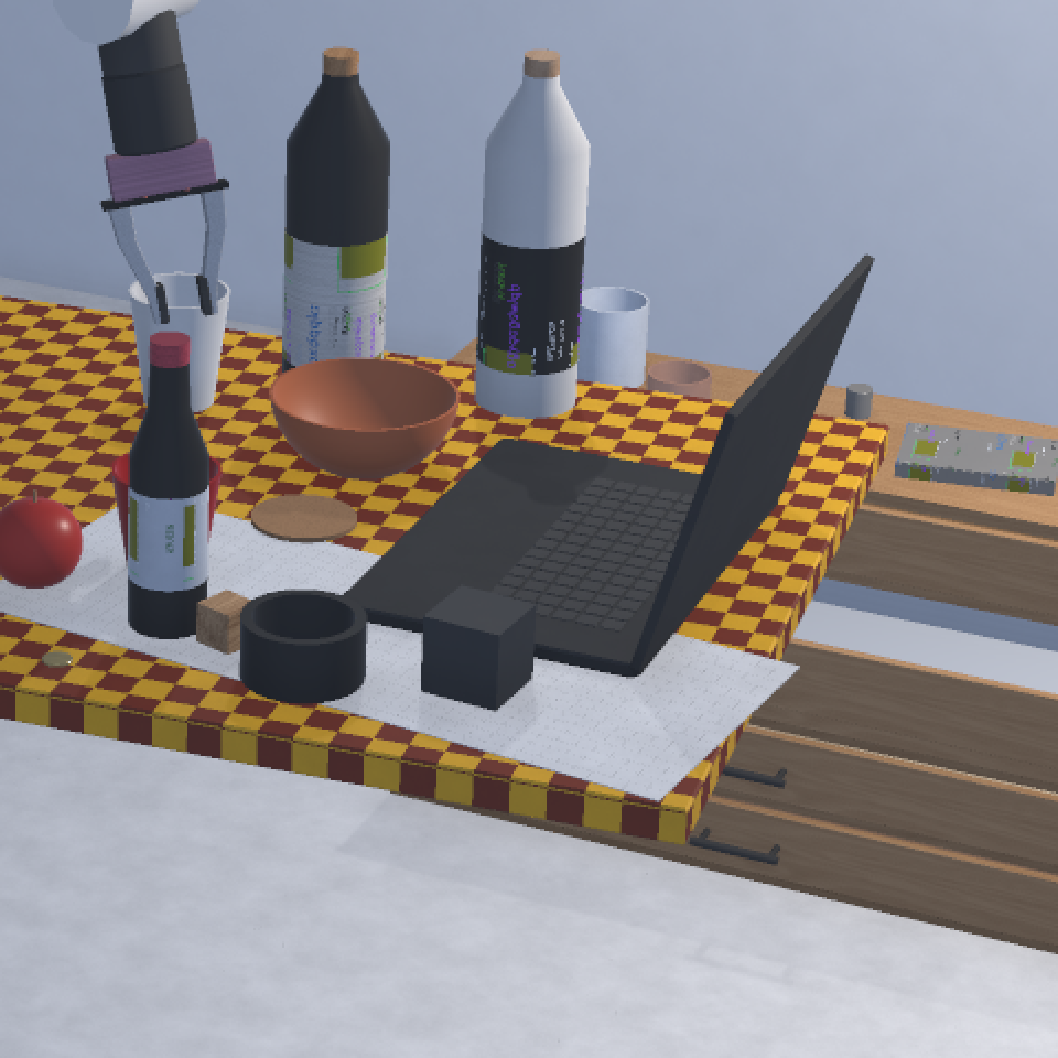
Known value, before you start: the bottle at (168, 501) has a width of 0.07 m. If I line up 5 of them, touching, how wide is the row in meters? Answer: 0.35 m
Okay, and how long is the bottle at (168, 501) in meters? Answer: ~0.28 m
